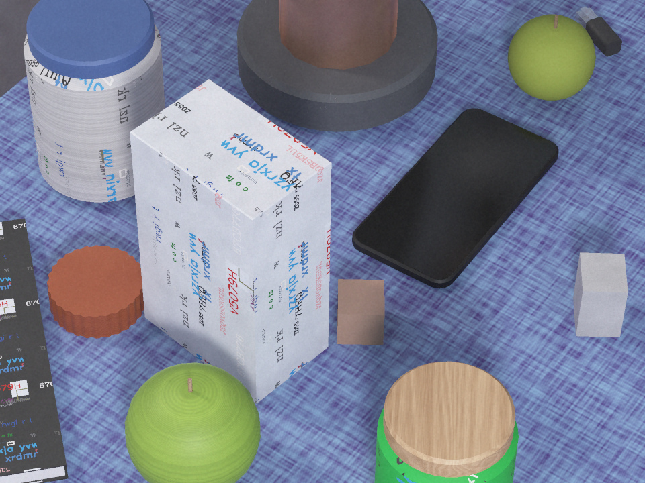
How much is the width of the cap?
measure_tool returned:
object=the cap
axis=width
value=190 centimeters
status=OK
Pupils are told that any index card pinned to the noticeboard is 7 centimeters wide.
Roughly 6 centimeters. The 190 centimeters figure must have the wrong number or unit.
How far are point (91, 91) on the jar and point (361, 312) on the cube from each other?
22 centimeters.
